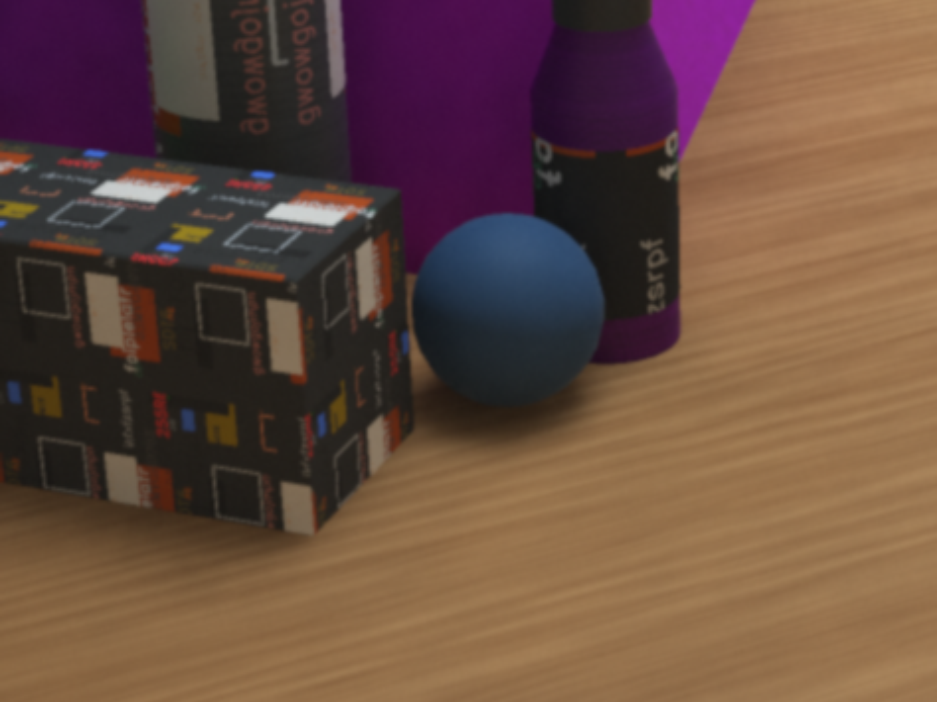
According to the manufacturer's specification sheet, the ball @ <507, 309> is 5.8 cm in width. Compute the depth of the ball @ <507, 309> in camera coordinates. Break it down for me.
Physical size ≈ 5.8 cm, as given
Edge pixels: (412, 310), (601, 310)
Size in pixels = 601 − 412 = 189 px
Focal length ≈ 2810 px
Distance = focal length × physical size / size in pixels = 2810 × 5.8 / 189 = 86.2 cm
